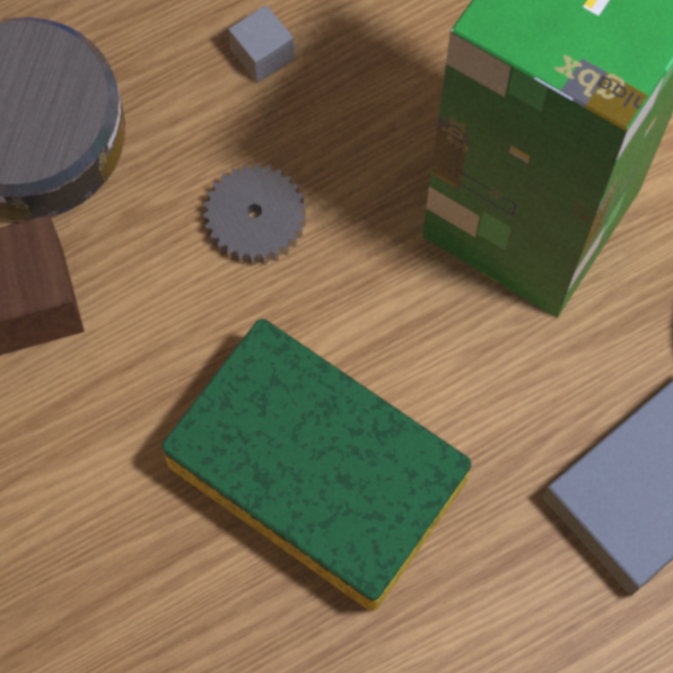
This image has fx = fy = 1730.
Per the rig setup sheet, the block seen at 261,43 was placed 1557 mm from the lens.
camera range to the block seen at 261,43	1557 mm
